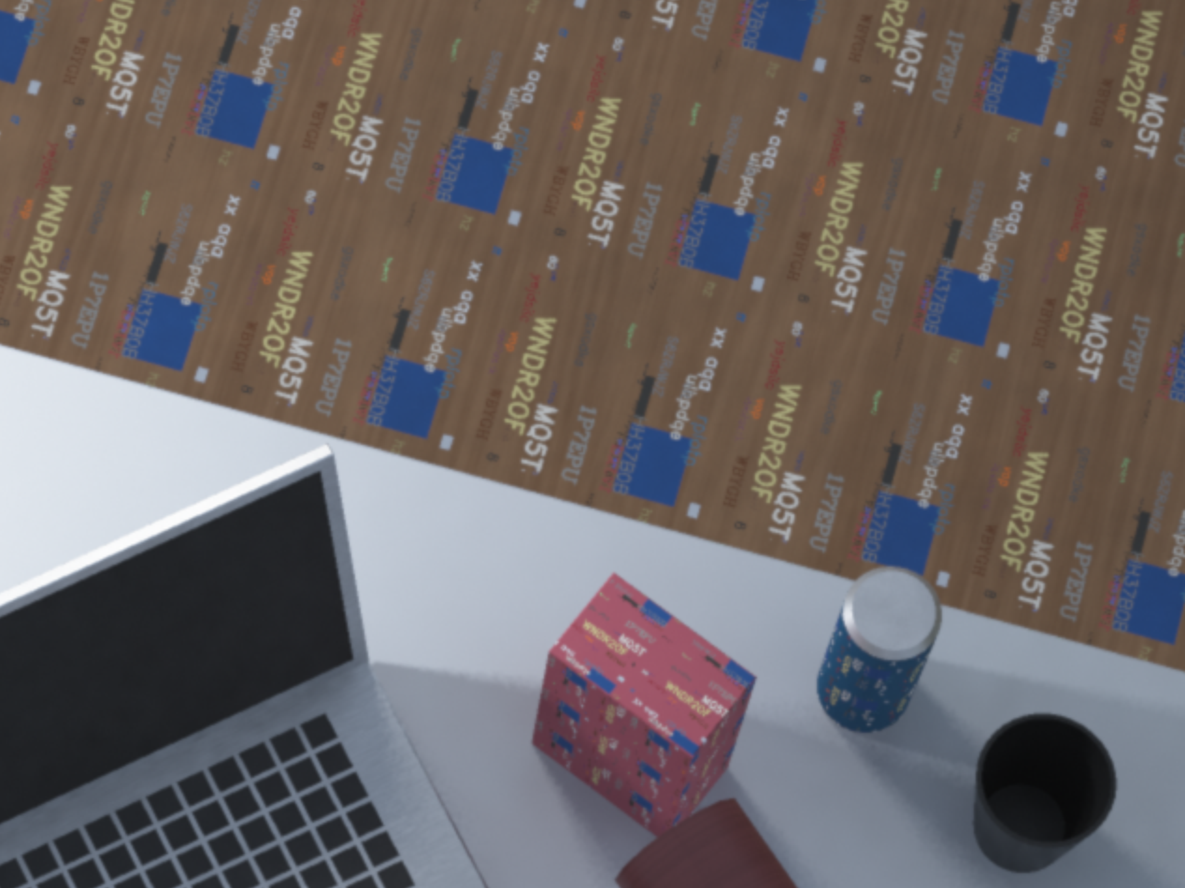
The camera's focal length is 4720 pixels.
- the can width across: 0.05 m.
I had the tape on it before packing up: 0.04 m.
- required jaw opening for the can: 0.04 m.
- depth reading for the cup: 2.06 m.
